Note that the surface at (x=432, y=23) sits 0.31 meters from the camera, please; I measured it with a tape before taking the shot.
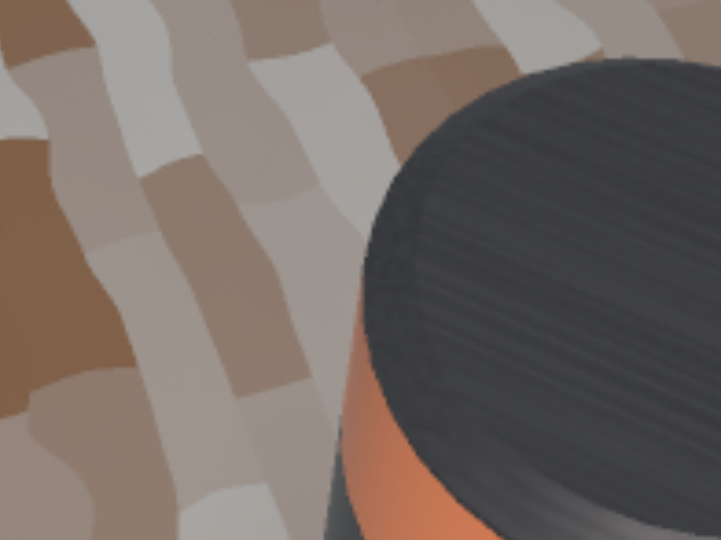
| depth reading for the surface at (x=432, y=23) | 0.31 meters |
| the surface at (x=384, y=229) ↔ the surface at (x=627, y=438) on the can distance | 0.027 meters |
